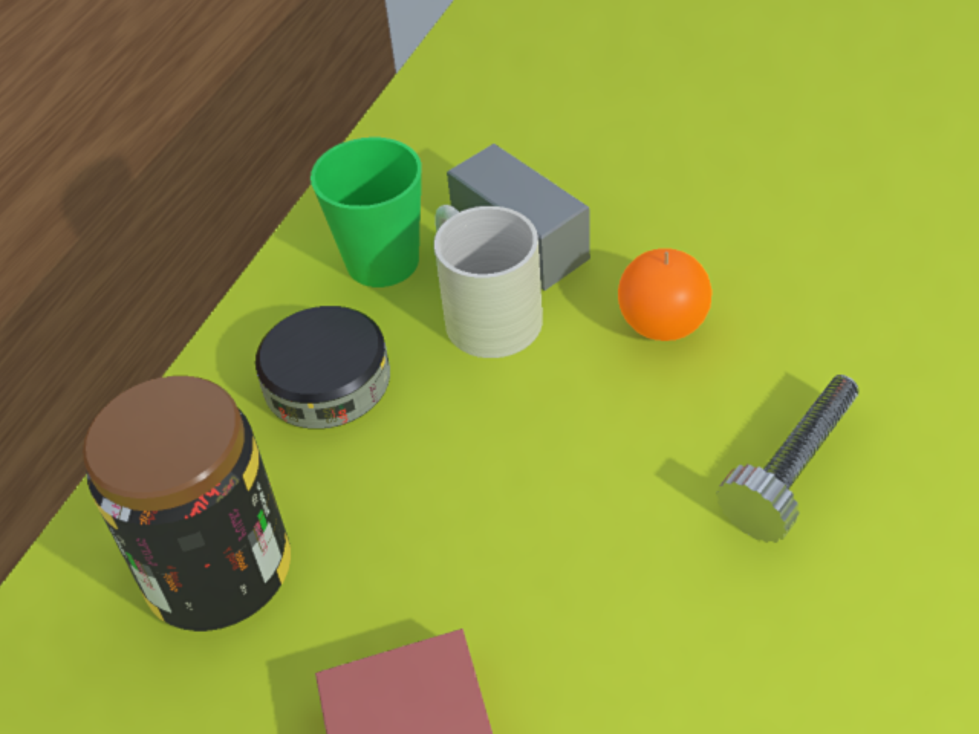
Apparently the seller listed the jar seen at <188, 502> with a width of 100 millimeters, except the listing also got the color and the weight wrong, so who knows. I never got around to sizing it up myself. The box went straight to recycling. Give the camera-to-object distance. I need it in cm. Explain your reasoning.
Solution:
Actual size ≈ 8.2 cm
Edge pixels: (116, 539), (263, 466)
Size in the image = √((263 - 116)² + (539 - 466)²) = 164 px
Focal length ≈ 1230 px
Depth = focal length · actual size / size in the image = 1230 · 8.2 / 164 = 61.5 cm
